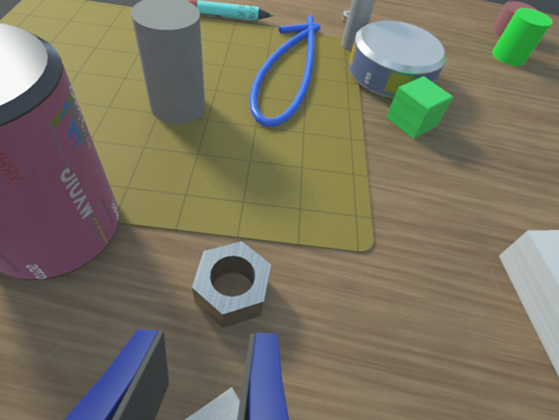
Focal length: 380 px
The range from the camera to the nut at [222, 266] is 0.217 metres.
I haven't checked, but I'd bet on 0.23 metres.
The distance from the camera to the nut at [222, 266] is 0.217 metres.
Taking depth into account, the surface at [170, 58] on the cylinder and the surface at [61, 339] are 0.183 metres apart.
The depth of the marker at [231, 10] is 0.395 metres.
